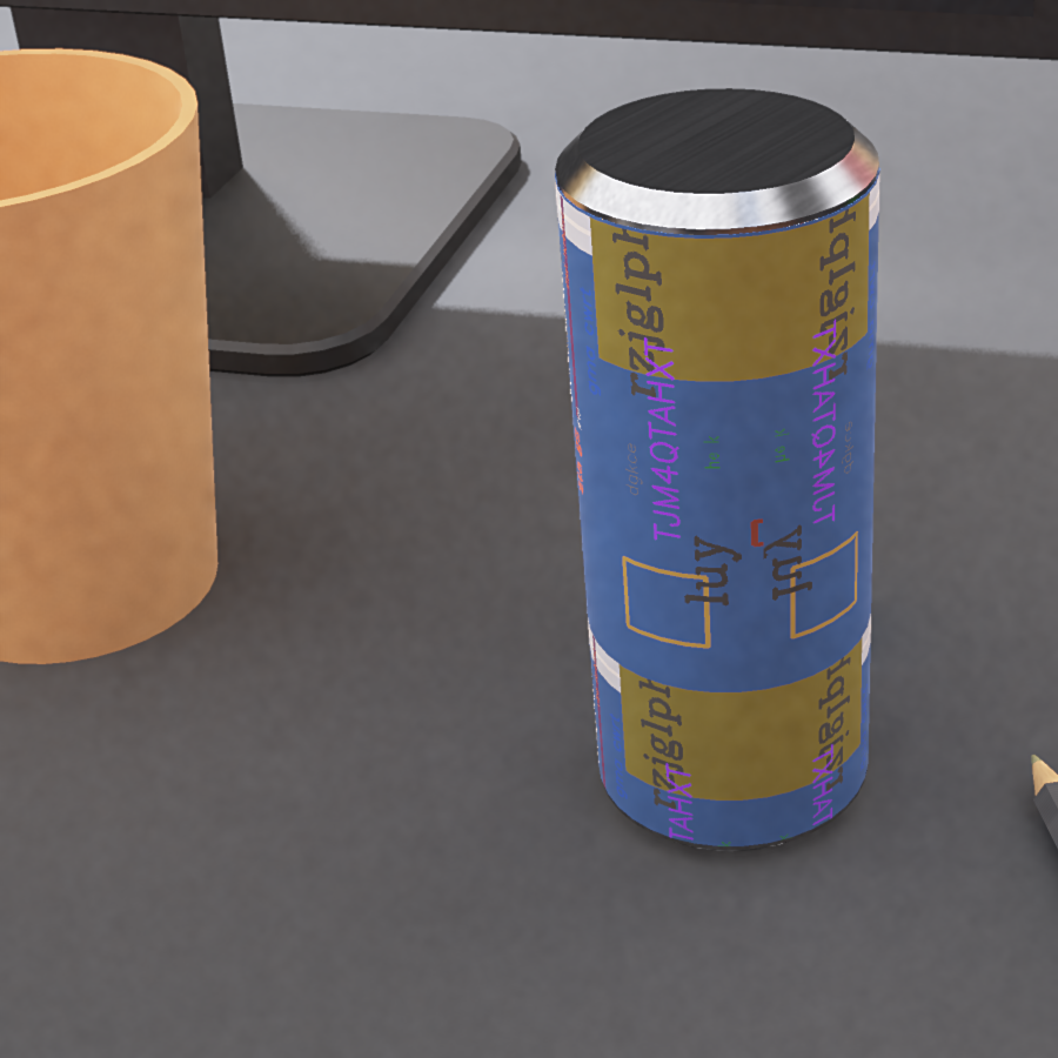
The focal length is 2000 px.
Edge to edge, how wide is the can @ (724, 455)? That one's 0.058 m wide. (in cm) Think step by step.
Physical span = 5.8 cm (your figure)
So the width is 5.8 cm.
